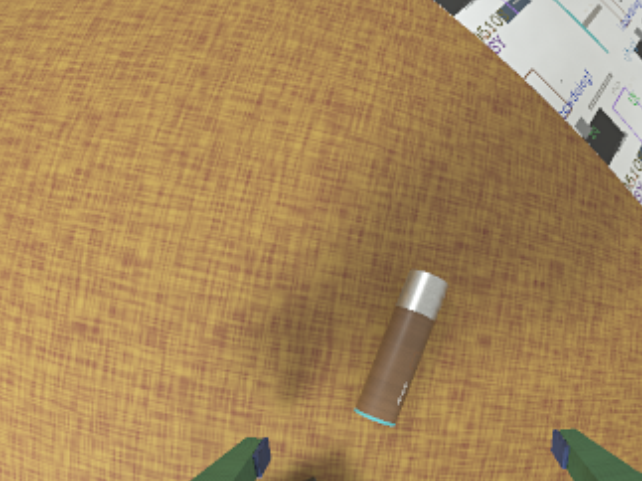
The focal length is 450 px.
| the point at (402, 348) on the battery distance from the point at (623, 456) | 16.3 cm |
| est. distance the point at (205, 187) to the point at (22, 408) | 13.1 cm |
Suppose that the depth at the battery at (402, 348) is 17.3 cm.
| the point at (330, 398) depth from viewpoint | 18.3 cm |
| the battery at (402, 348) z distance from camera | 17.3 cm |
